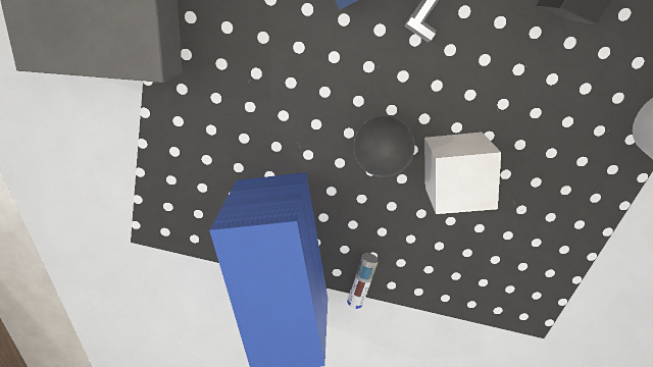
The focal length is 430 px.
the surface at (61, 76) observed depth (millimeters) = 310
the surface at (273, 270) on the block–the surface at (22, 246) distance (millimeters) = 1330
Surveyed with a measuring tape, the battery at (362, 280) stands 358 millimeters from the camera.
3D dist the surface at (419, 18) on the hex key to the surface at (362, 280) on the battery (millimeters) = 207
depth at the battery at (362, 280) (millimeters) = 358
